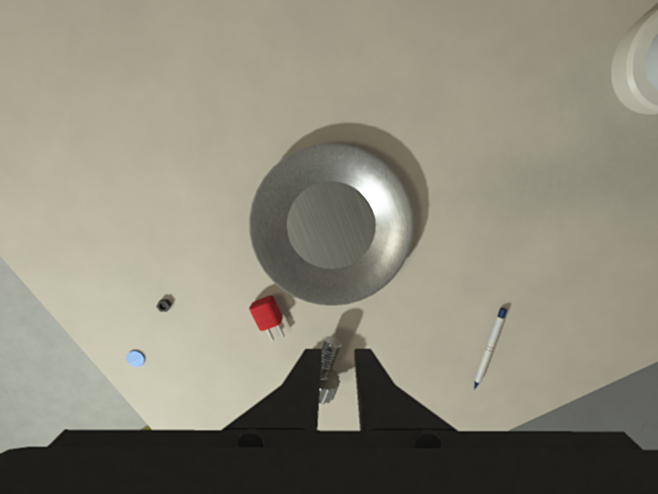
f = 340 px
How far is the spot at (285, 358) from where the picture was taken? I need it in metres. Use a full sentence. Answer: The distance from the camera to the spot at (285, 358) is 0.397 meters.
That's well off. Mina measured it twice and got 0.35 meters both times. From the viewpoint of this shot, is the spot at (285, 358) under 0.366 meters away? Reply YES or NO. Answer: YES
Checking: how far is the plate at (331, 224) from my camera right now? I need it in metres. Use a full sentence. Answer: Relative to the camera, the plate at (331, 224) sits at a depth of 0.311 meters.
